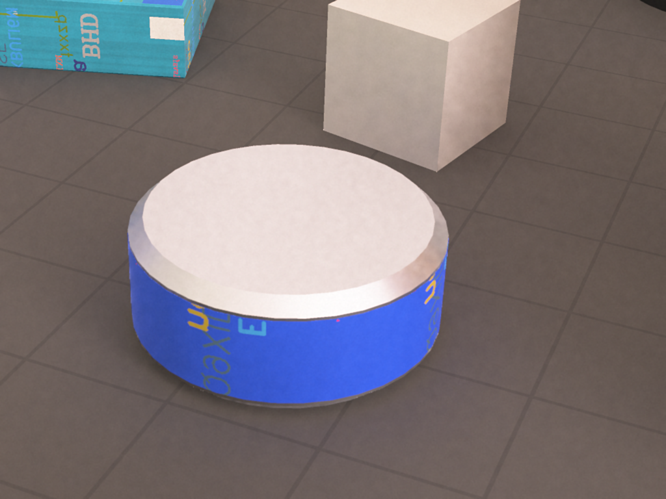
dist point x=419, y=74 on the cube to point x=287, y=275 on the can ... 13cm
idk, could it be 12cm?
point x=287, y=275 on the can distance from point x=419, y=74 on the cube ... 13cm
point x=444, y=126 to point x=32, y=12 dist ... 16.3cm
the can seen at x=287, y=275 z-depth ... 32cm
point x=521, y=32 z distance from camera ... 54.4cm
